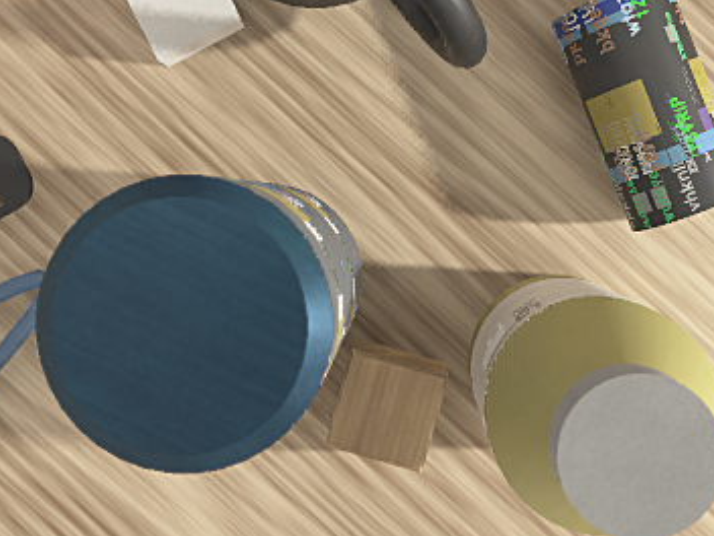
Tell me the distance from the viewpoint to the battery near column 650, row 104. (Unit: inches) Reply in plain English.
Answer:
It's roughly 11.8 in from the lens.
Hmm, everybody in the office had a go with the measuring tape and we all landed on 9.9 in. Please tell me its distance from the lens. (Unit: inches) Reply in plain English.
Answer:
The camera is 9.9 in from the battery near column 650, row 104.
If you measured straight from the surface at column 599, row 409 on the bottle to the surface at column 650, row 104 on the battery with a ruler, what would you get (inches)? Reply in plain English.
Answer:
3.8 in
